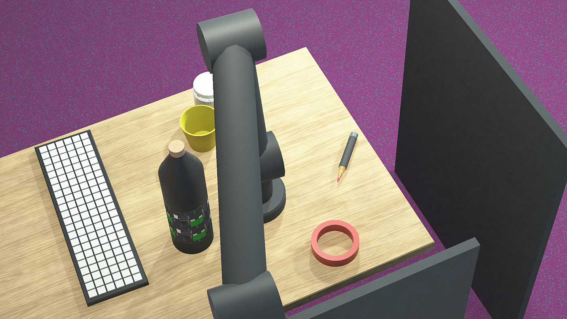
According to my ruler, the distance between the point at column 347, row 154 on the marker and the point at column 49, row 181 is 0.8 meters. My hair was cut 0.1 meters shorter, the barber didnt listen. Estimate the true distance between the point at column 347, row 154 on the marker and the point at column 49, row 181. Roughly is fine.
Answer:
0.8 meters
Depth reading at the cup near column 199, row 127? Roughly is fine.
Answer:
2.9 meters
